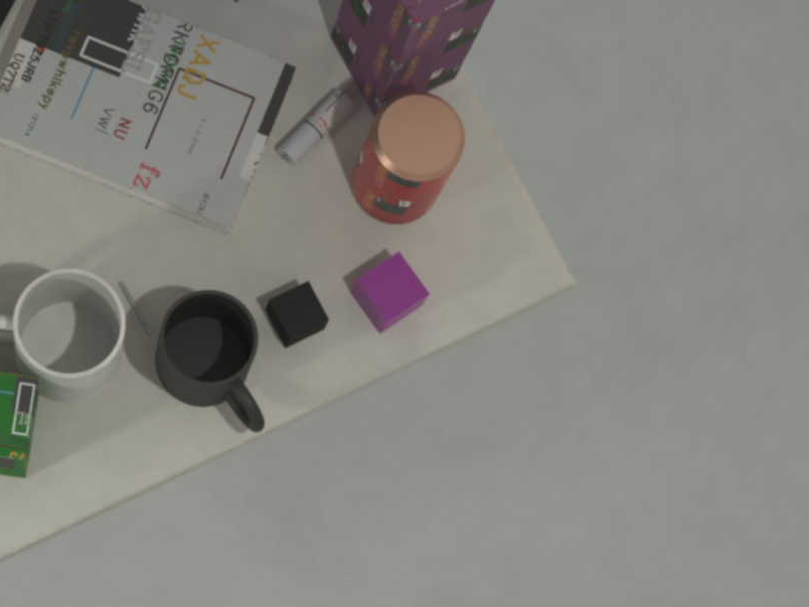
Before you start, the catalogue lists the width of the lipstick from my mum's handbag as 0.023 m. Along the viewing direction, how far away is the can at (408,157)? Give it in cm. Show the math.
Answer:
Actual size: about 6.3 cm
Opposite edges: (366, 139), (449, 176)
Size in pixels = sqrt((449 - 366)^2 + (176 - 139)^2) = 91 px
Focal length: about 2320 px
Distance from the camera = focal length * actual size / size in pixels = 2320 * 6.3 / 91 = 160.6 cm
